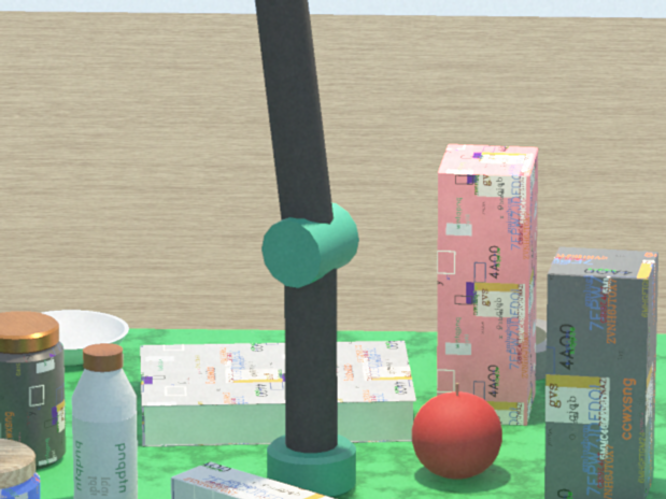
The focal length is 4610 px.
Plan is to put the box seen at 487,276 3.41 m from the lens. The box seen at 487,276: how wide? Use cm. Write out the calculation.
Depth ≈ 365.5 cm
Edge pixels: (438, 284), (536, 285)
Apparent size = √((536 - 438)² + (285 - 284)²) = 98 px
Real size = depth × apparent size / focal length = 365.5 × 98 / 4610 = 7.8 cm
